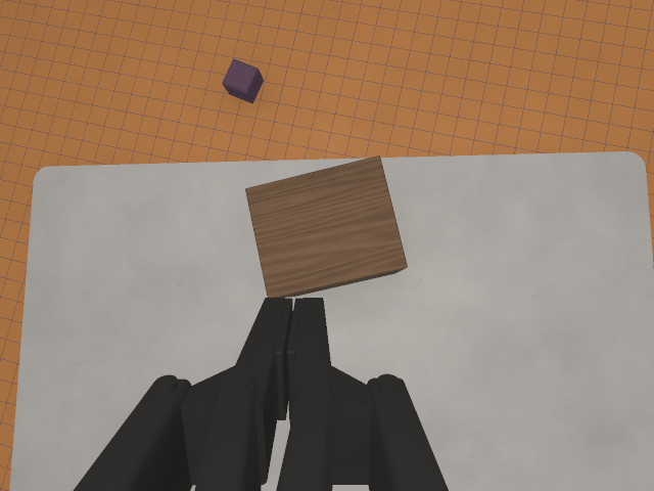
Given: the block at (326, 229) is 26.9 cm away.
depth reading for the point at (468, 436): 34.9 cm
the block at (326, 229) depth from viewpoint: 26.9 cm
